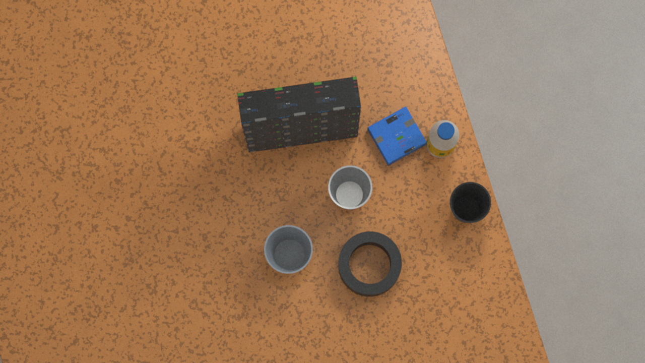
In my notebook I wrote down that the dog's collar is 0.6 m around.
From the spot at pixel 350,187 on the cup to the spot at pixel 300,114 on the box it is 0.3 m.
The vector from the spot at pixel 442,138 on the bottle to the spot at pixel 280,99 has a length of 0.3 m.
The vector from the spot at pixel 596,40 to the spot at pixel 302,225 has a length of 1.1 m.
